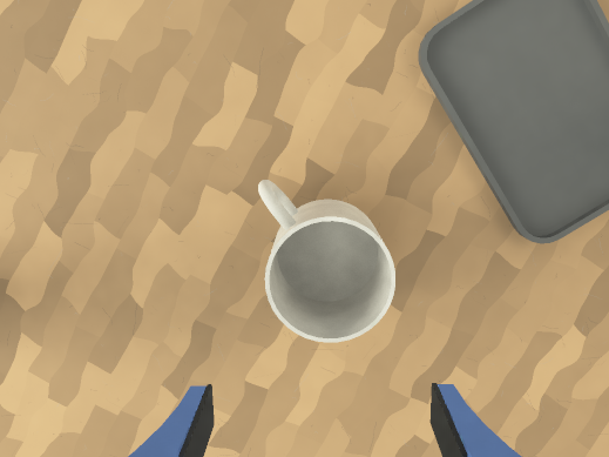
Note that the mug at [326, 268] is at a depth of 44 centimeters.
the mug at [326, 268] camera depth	44 centimeters
